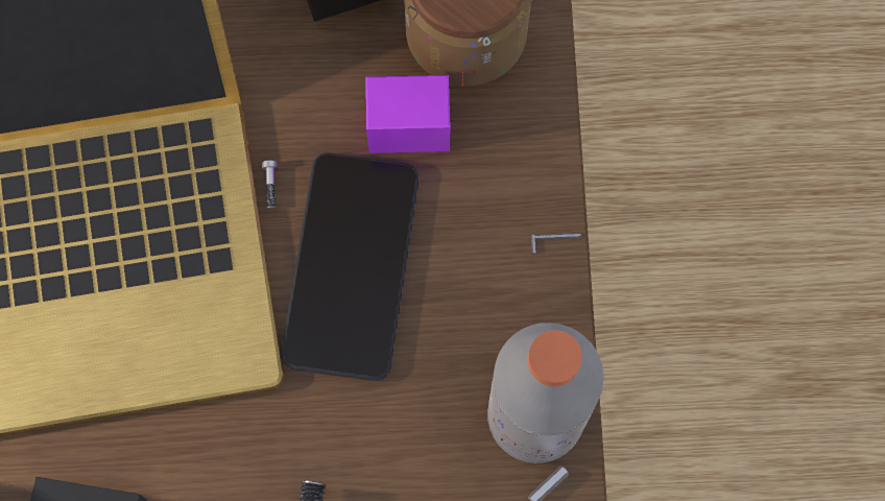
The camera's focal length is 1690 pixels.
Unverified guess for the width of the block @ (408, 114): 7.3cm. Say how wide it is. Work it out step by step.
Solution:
Distance ≈ 113.8 cm
Endpoints: (366, 115), (448, 113)
Span in the image = sqrt((448 - 366)^2 + (115 - 113)^2) = 82 px
True span = distance * span in the image / focal length = 113.8 * 82 / 1690 = 5.5 cm
